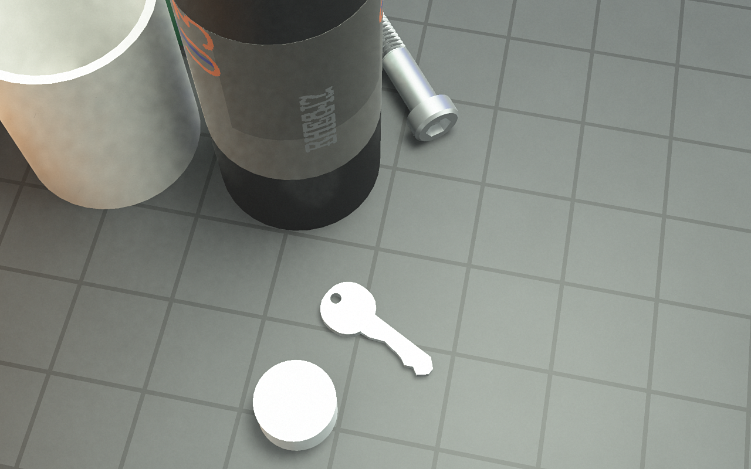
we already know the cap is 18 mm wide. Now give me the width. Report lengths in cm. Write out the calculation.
Real span ≈ 1.8 cm (your figure)
No estimate is needed, so the answer is 1.8 cm.
